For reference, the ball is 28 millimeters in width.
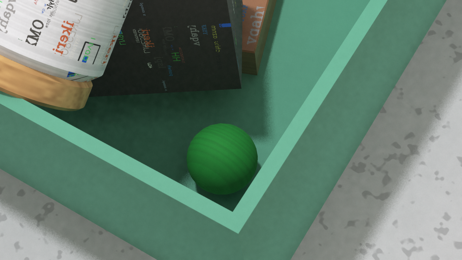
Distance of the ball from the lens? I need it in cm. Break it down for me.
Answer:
Physical span = 2.8 cm (your figure)
Edge pixels: (186, 159), (257, 159)
Apparent span = 257 - 186 = 71 px
Focal length ≈ 820 px
Depth = focal length * physical span / apparent span = 820 * 2.8 / 71 = 32.3 cm
